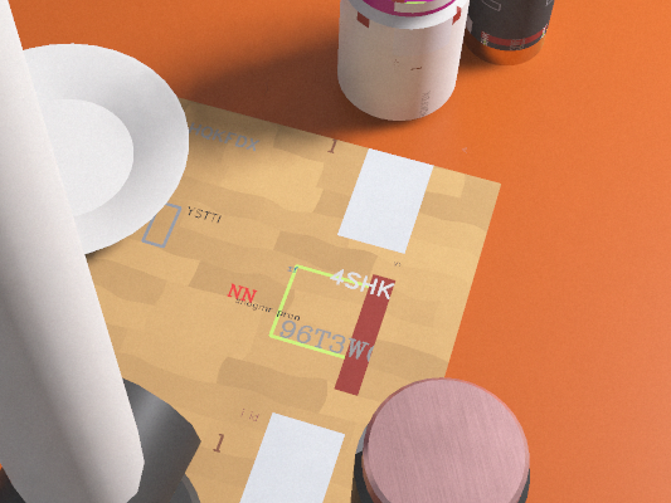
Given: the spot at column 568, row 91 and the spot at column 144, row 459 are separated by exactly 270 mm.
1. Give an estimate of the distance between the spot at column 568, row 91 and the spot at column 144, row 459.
270 mm.
